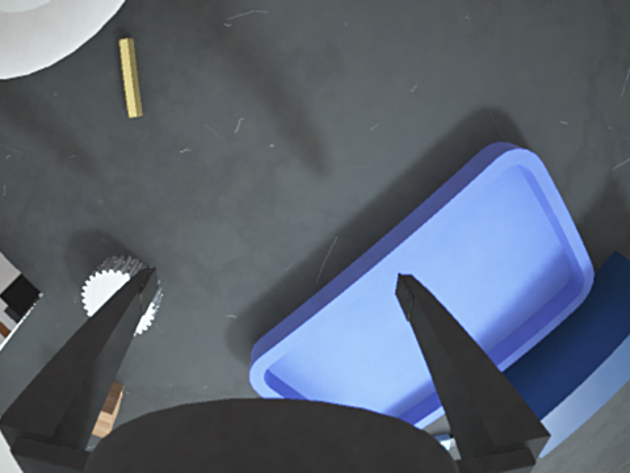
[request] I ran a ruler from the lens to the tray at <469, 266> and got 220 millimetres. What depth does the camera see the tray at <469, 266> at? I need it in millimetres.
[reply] The depth is 220 millimetres.
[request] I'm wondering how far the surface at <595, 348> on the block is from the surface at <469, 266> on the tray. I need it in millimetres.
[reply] It comes to 101 millimetres.
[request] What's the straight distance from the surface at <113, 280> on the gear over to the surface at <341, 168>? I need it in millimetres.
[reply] Straight line: 124 millimetres.
